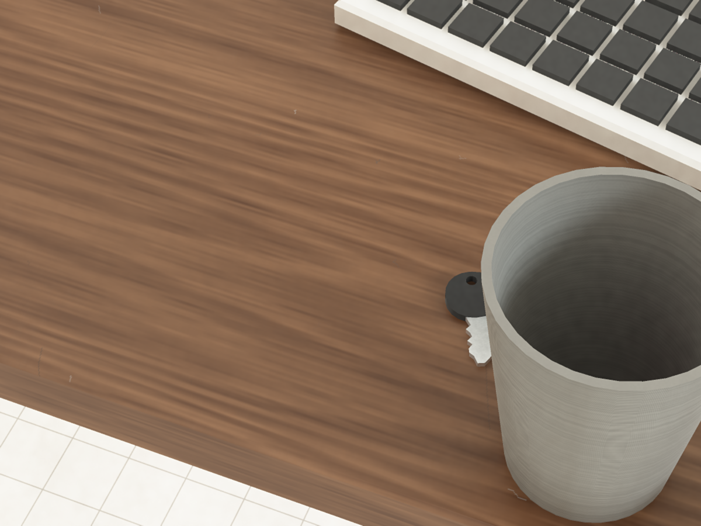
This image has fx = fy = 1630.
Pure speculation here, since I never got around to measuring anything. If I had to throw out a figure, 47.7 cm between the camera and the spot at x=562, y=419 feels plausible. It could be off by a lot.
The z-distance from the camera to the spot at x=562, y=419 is 46.7 cm.
